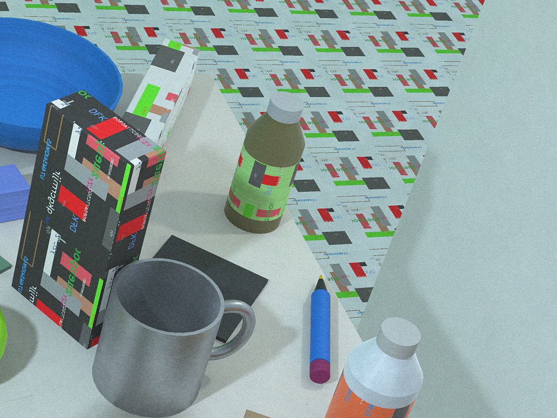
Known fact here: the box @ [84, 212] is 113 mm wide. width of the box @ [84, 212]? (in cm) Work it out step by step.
Physical size = 11.3 cm (your figure)
Answer: 11.3 cm
